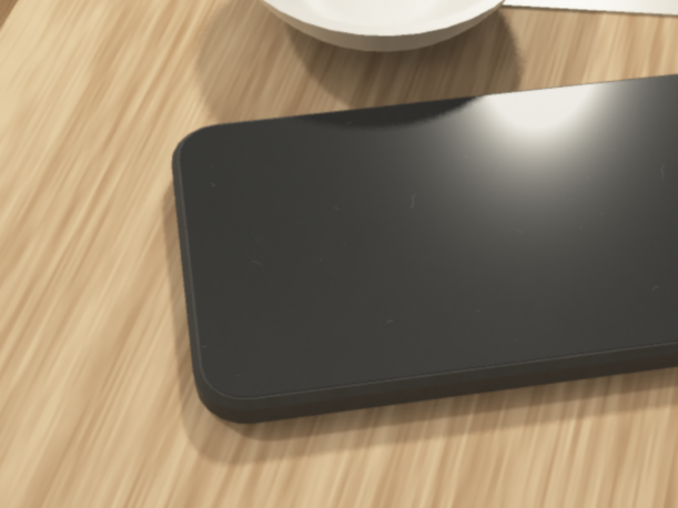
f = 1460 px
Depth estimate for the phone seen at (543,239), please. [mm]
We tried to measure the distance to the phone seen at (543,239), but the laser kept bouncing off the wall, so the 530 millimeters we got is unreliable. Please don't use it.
309 millimeters
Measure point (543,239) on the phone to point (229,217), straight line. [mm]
67 millimeters
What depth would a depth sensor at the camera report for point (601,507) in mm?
278 millimeters
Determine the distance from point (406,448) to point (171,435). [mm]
47 millimeters
